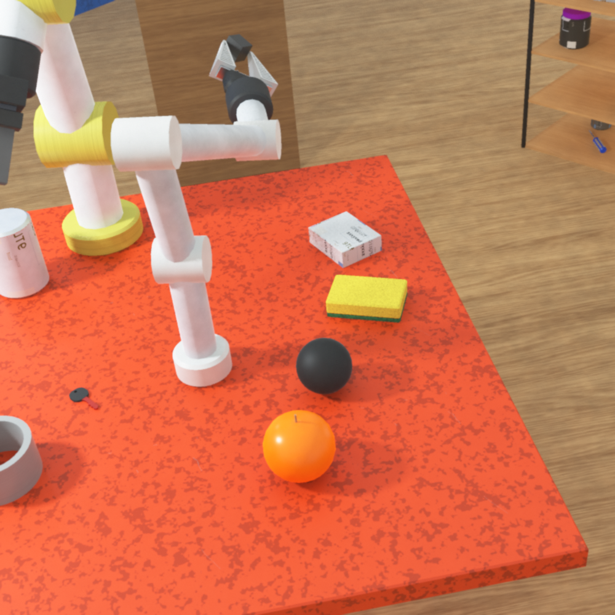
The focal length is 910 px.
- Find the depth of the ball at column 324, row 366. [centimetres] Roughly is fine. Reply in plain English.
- 104 centimetres.
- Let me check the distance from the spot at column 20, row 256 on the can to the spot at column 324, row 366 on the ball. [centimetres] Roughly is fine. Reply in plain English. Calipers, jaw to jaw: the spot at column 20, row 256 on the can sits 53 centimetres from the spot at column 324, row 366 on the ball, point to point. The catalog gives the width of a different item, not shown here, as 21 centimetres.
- 53 centimetres
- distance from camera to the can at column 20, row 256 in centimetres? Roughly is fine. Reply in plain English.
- 137 centimetres.
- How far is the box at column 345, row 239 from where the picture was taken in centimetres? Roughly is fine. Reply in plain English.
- The camera is 141 centimetres from the box at column 345, row 239.
